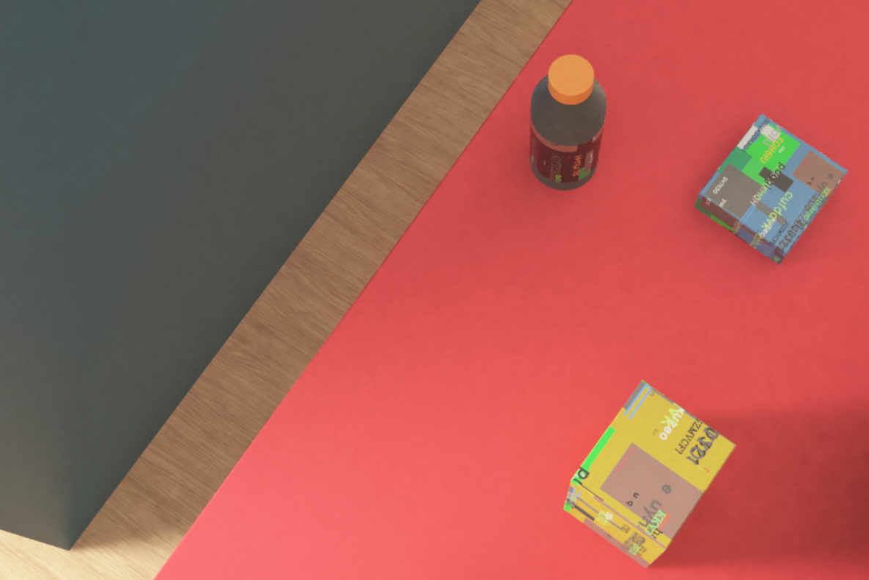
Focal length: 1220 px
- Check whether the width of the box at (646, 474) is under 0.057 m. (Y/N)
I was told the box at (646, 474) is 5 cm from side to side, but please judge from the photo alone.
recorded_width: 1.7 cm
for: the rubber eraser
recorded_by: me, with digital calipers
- N
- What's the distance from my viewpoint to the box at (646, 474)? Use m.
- 0.726 m
